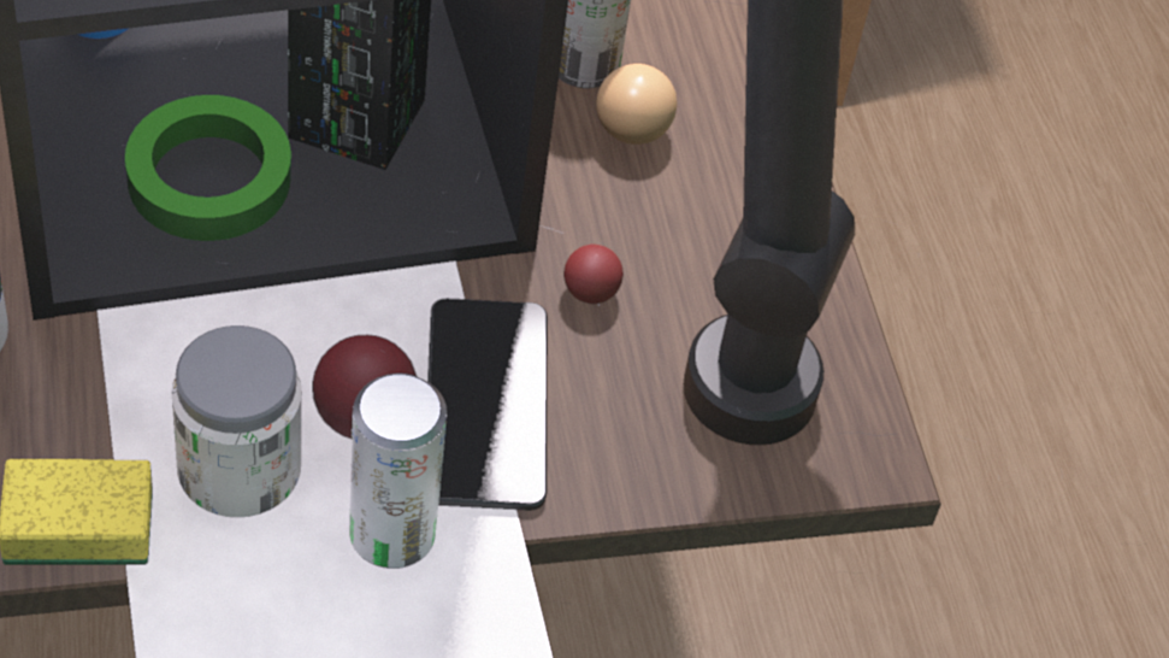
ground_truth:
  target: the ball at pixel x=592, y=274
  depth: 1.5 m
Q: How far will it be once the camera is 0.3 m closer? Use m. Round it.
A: 1.2
